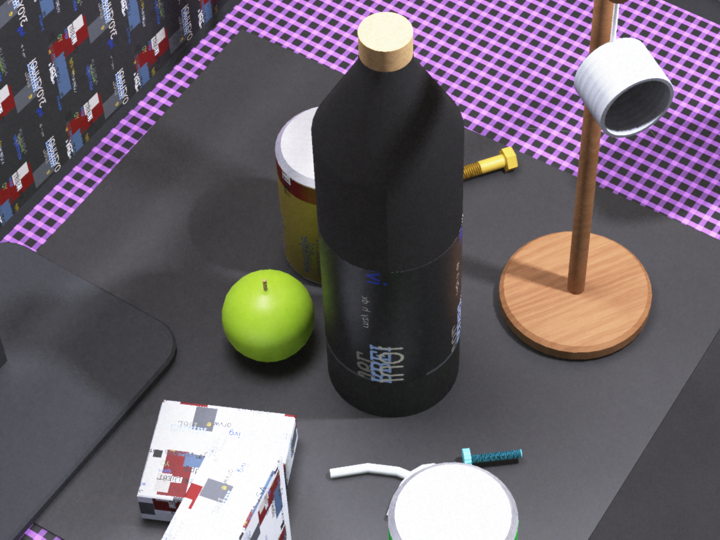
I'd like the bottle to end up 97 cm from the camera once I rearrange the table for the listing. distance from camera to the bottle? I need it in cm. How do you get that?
Physical size ≈ 8.5 cm
Opposite edges: (317, 214), (462, 214)
Size in pixels = 462 − 317 = 145 px
Focal length ≈ 1920 px
Depth = focal length × physical size ÷ size in pixels = 1920 × 8.5 ÷ 145 = 112.6 cm
